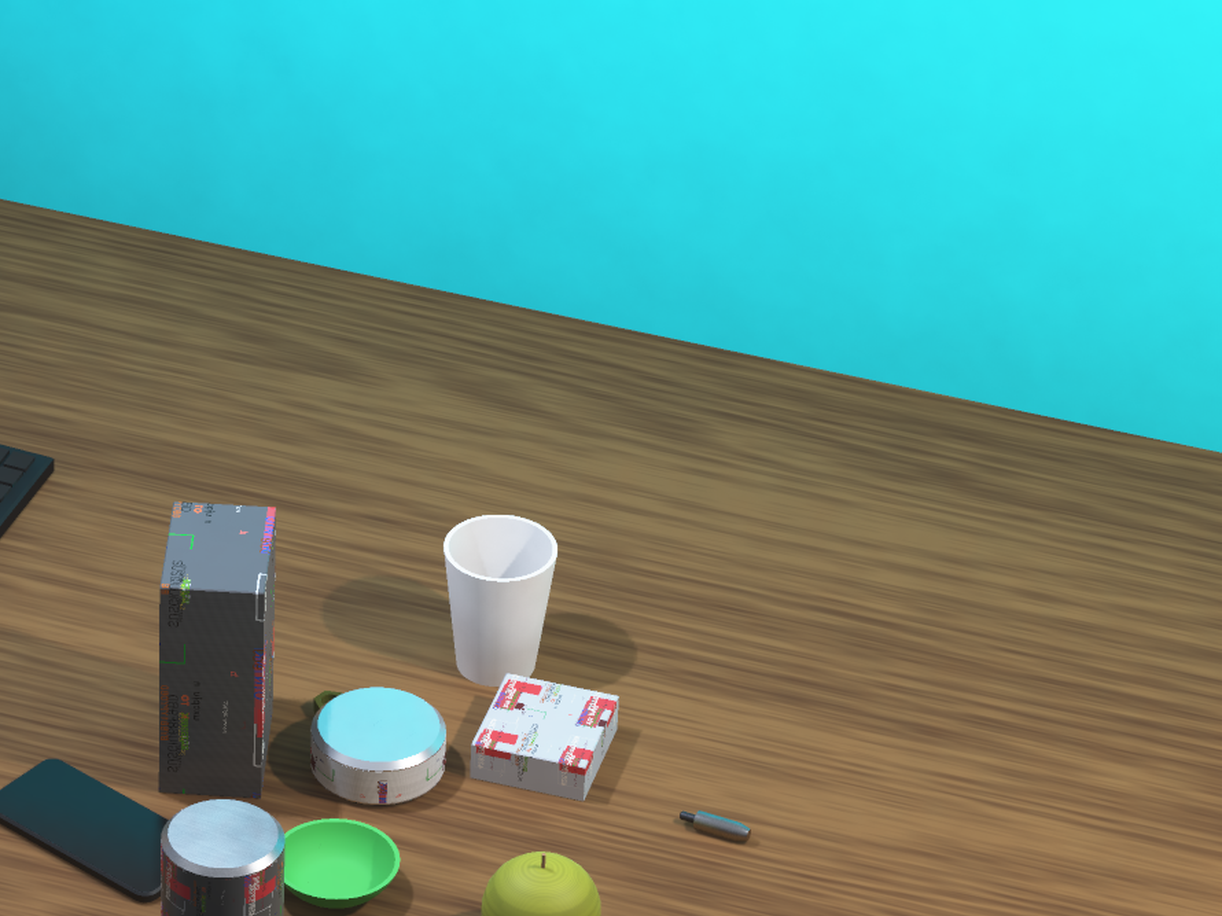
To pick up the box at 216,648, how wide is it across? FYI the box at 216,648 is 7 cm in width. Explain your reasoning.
Actual size = 7.0 cm (your figure)
Answer: 7.0 cm
